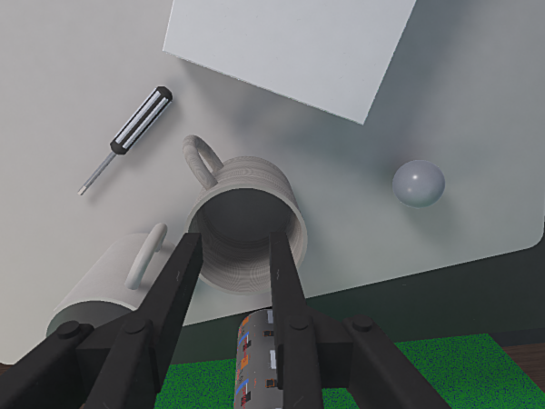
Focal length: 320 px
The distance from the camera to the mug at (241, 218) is 306mm.
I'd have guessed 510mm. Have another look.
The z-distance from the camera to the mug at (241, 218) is 306mm.
